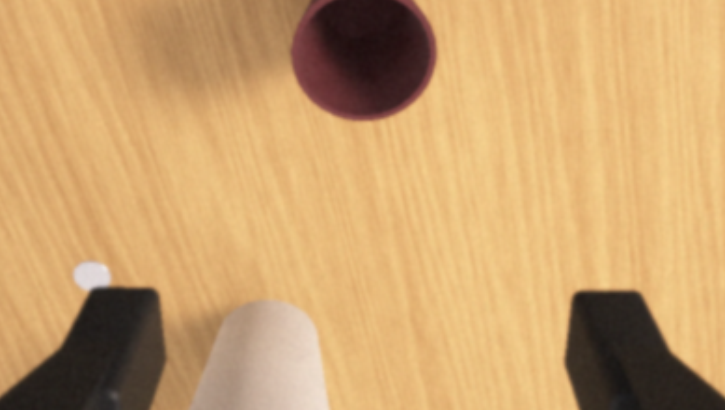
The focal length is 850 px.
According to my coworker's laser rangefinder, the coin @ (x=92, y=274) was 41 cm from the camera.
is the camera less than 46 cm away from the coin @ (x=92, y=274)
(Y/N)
Y
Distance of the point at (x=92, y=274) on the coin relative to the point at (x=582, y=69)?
roughly 25 cm
